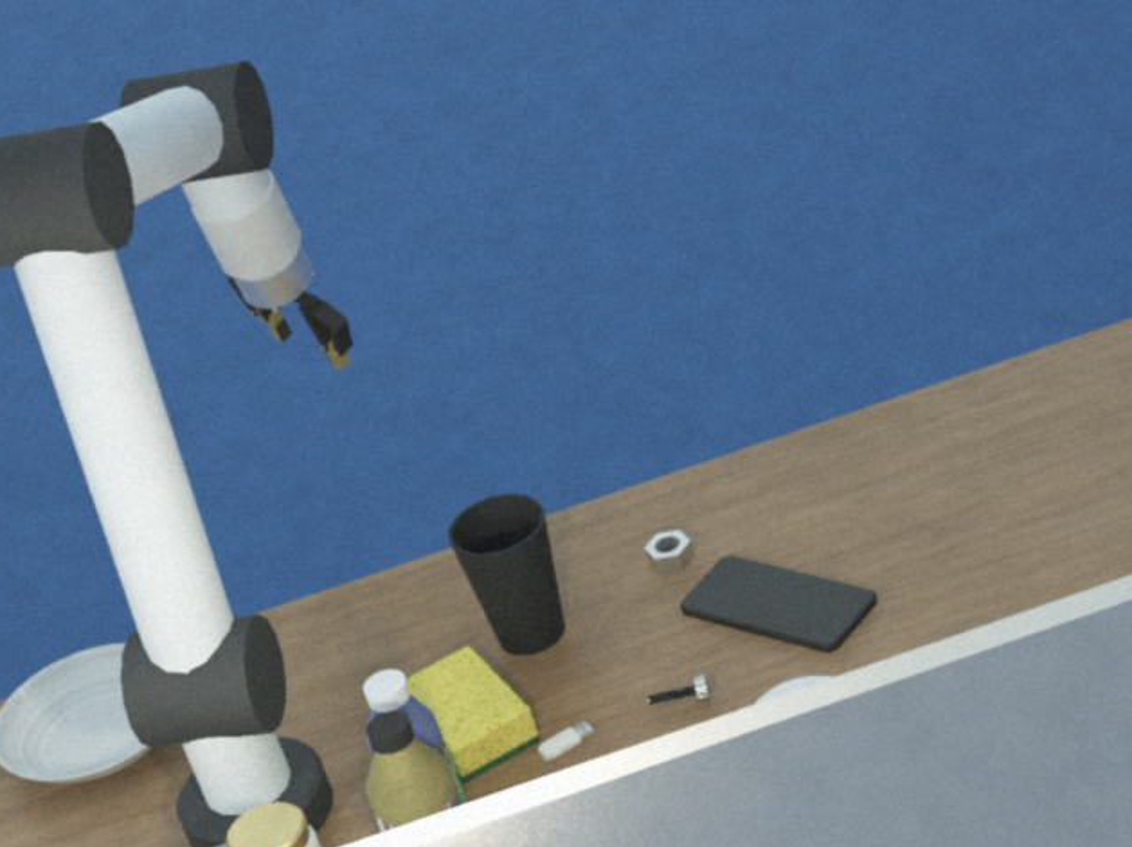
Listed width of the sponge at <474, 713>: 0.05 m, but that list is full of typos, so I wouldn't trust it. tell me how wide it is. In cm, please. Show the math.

Distance from the camera ≈ 220.4 cm
Edges: (439, 729), (510, 690)
Size in the image = sqrt((510 - 439)^2 + (729 - 690)^2) = 81 px
Focal length ≈ 2990 px
True size = distance from the camera * size in the image / focal length = 220.4 * 81 / 2990 = 6.0 cm
